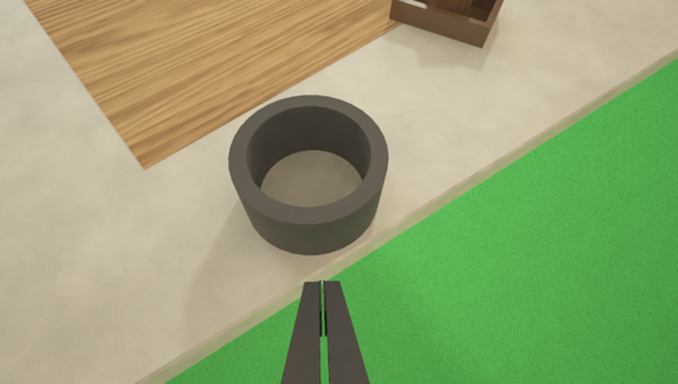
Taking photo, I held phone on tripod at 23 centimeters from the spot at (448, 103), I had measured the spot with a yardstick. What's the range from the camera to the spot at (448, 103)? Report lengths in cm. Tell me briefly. It's 23 centimeters, as stated.
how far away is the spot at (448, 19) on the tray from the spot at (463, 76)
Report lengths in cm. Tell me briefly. Straight line: 5 centimeters.
